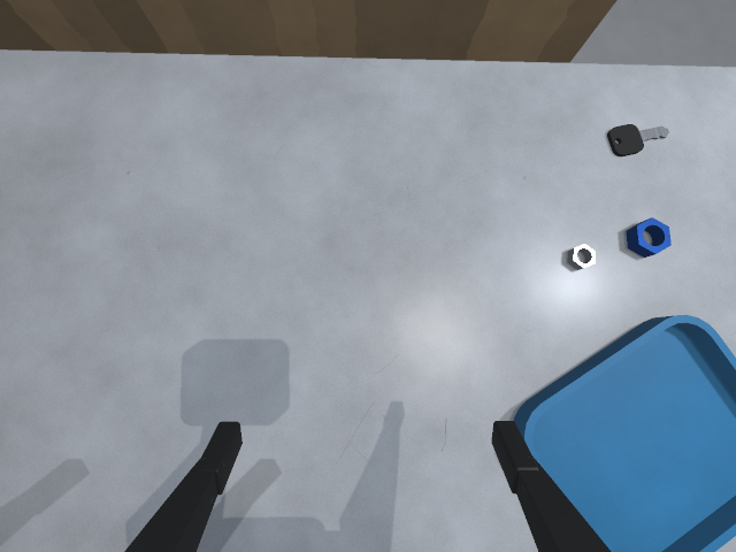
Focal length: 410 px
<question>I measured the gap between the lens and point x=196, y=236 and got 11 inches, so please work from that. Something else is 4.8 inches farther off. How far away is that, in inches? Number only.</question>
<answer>15.8</answer>
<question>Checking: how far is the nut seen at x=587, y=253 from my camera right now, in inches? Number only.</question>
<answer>11.2</answer>
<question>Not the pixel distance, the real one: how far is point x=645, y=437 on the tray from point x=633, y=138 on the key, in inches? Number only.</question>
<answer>8.2</answer>
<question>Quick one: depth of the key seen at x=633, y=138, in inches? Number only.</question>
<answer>11.8</answer>
